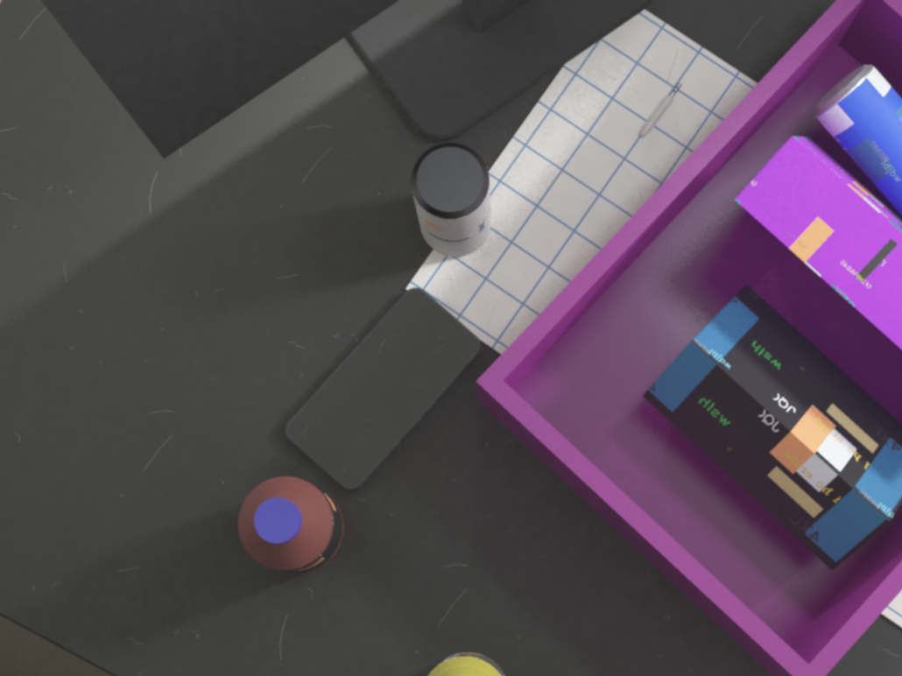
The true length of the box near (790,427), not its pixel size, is 178 mm.
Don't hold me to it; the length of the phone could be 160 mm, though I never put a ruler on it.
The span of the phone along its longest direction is 149 mm.
